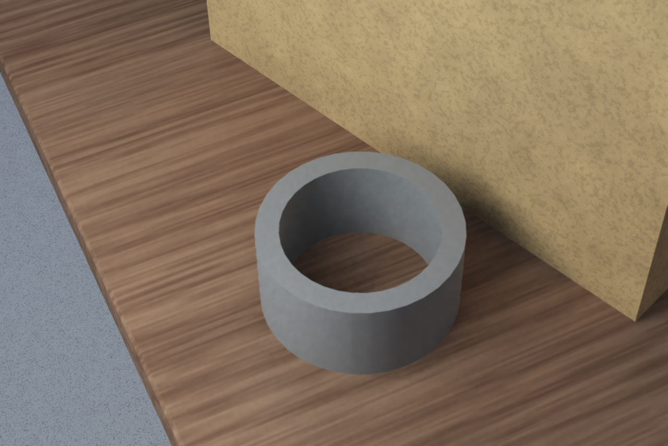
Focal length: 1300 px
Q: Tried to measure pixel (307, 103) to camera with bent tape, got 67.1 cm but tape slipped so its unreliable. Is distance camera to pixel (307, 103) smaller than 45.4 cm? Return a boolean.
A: false
